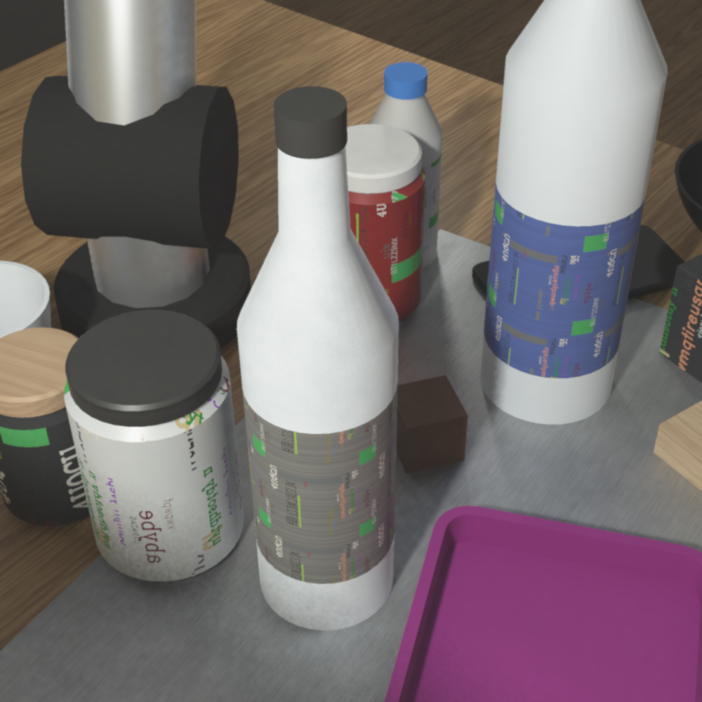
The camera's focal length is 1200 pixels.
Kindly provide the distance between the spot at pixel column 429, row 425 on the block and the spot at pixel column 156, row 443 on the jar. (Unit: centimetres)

18.8

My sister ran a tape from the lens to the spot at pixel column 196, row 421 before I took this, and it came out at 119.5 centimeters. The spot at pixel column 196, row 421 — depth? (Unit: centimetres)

119.5

